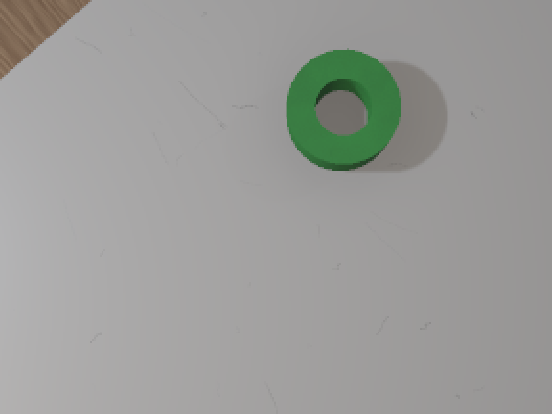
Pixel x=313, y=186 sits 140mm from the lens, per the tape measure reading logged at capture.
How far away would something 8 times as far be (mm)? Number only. 1120
